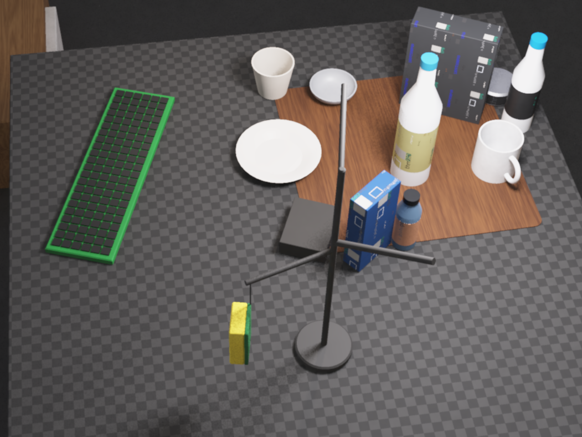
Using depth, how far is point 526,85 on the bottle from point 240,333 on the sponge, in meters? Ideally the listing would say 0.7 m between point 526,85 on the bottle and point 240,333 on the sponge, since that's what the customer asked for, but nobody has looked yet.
about 0.8 m
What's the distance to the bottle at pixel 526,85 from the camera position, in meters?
about 2.1 m
